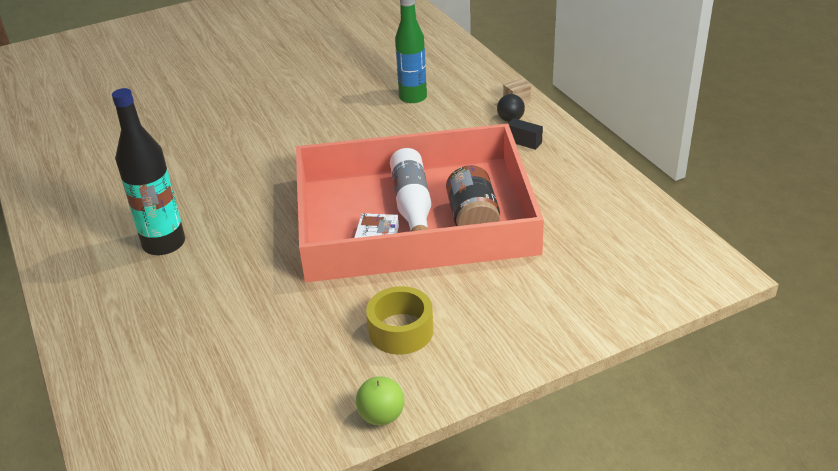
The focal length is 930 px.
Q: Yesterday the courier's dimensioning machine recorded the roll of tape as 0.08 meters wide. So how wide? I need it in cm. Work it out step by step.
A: Real span: about 8.0 cm (your figure)
No estimate is needed, so the answer is 8.0 cm.
